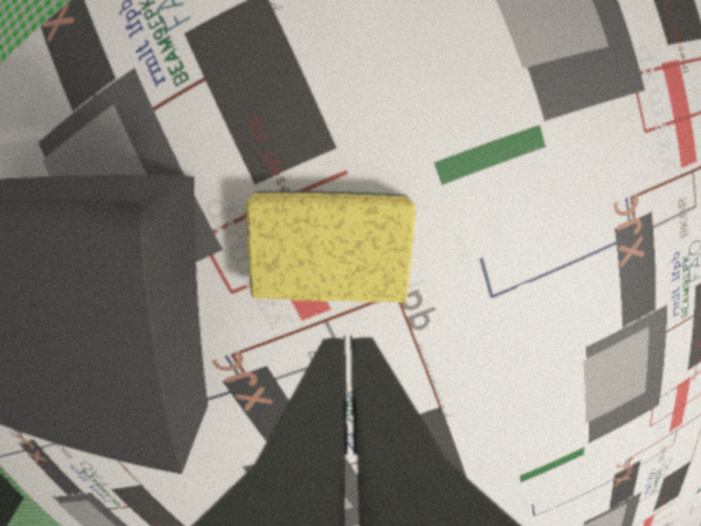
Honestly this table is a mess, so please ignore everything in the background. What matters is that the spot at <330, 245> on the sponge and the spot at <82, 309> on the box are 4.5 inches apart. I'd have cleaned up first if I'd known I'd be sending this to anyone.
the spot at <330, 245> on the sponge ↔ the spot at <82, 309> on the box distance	4.5 inches
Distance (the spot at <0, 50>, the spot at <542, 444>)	46.7 inches
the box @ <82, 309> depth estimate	5.6 inches
